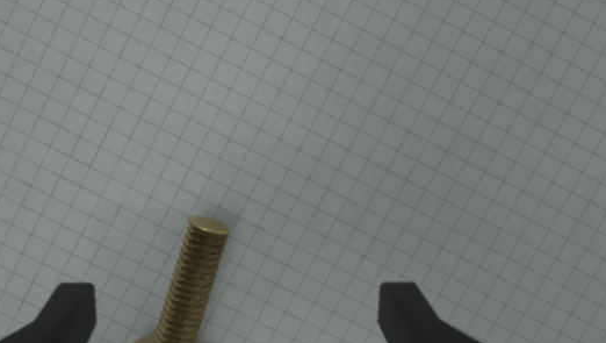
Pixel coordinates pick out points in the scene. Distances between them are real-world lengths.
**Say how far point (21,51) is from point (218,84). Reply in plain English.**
I'd say 9.4 cm.

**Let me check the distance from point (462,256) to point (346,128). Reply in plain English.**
The distance is about 8.6 cm.

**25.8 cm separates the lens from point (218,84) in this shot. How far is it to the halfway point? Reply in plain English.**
That would be 12.9 cm.

